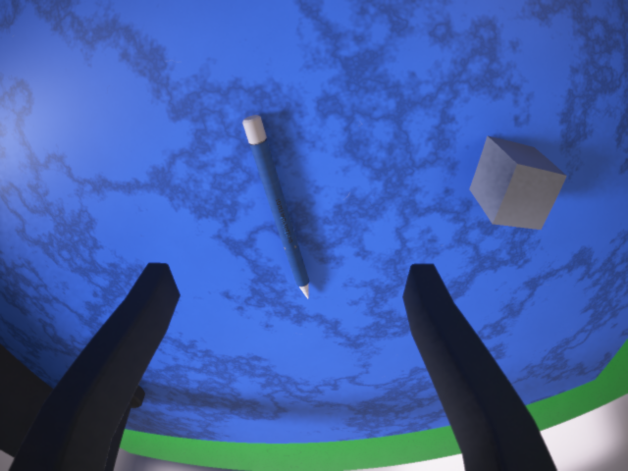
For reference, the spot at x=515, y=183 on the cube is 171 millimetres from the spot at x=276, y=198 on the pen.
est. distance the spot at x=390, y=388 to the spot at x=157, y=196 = 421 millimetres
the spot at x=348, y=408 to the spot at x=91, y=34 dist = 607 millimetres
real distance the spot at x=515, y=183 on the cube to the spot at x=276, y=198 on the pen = 171 millimetres
